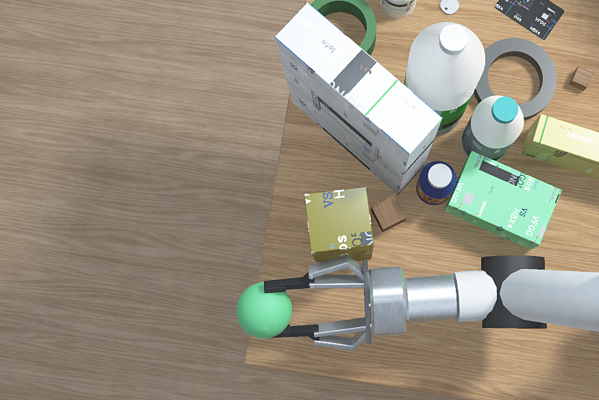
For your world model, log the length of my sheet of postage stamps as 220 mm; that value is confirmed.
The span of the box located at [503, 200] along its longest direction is 127 mm.
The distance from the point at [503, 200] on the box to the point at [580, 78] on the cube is 216 mm.
